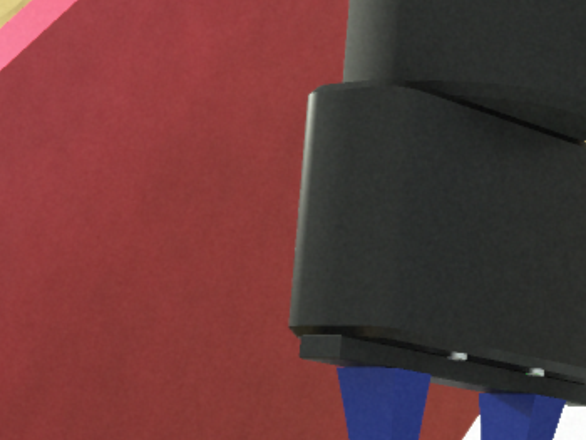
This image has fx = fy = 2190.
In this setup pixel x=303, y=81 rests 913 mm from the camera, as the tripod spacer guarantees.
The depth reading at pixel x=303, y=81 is 913 mm.
